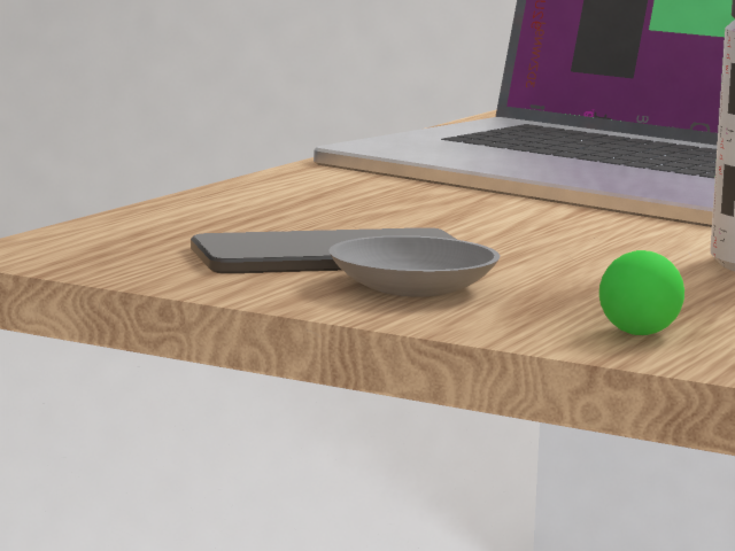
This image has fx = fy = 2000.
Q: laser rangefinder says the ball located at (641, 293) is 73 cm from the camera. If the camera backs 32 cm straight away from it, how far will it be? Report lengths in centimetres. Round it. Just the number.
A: 105
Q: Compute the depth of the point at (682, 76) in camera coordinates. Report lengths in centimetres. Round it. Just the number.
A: 117
